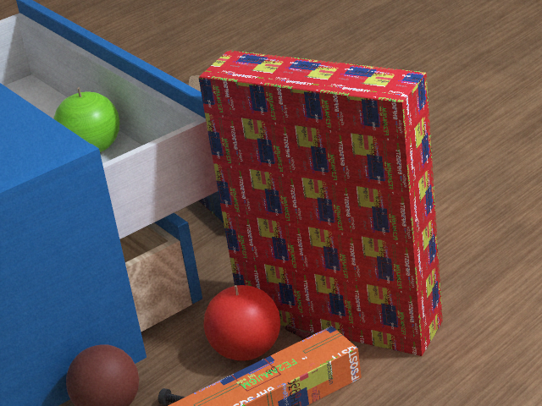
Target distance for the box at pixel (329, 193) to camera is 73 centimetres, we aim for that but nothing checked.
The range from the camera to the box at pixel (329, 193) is 113 centimetres.
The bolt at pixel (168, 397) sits 116 centimetres from the camera.
